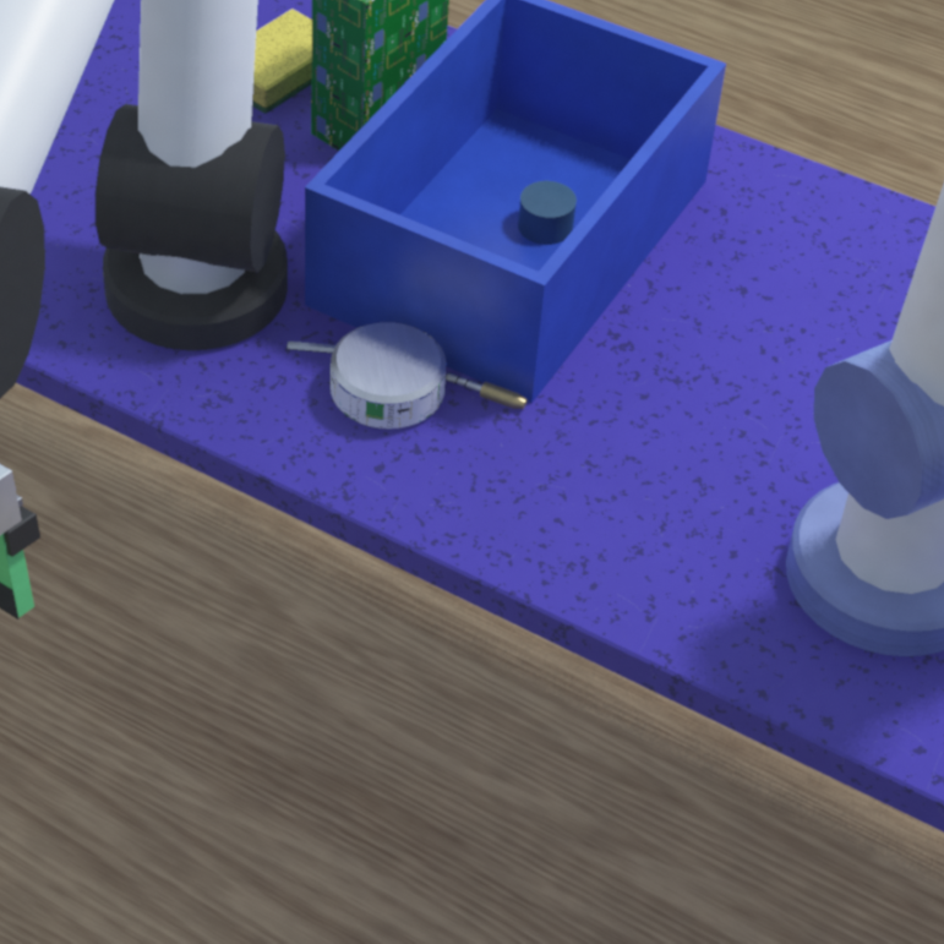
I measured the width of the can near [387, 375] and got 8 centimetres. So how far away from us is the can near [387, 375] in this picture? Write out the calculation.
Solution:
True size = 8.0 cm, as given
Opposite edges: (331, 375), (445, 375)
Size in the image = 445 - 331 = 114 px
Focal length ≈ 2210 px
Depth = focal length × true size / size in the image = 2210 × 8.0 / 114 = 155.1 cm
